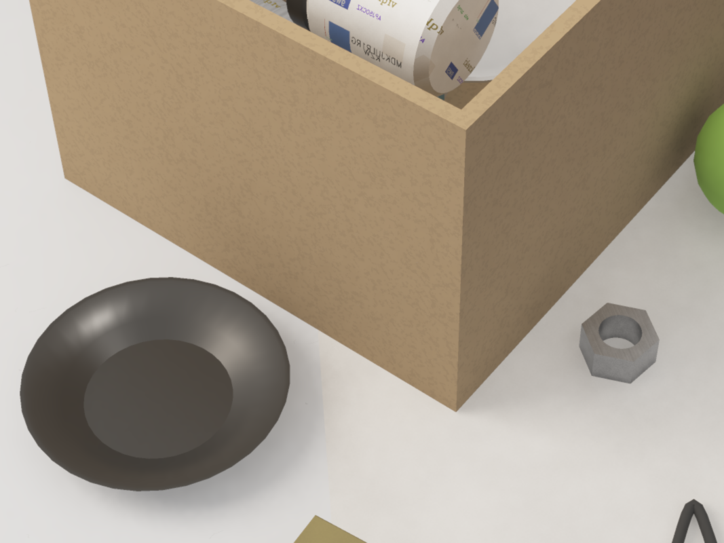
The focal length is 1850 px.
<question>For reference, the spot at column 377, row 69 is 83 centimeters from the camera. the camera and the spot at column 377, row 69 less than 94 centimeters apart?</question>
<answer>yes</answer>
